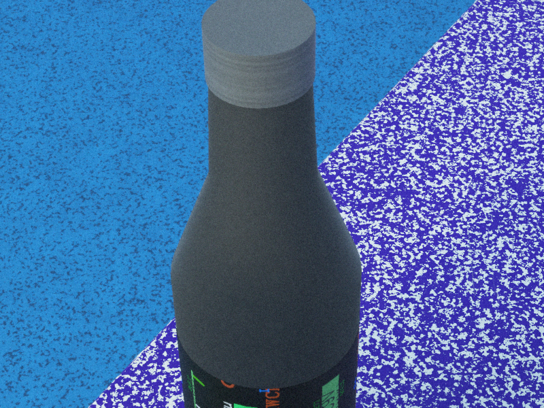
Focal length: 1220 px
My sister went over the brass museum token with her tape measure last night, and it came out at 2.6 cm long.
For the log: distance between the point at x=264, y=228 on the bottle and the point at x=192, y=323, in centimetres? 4.4
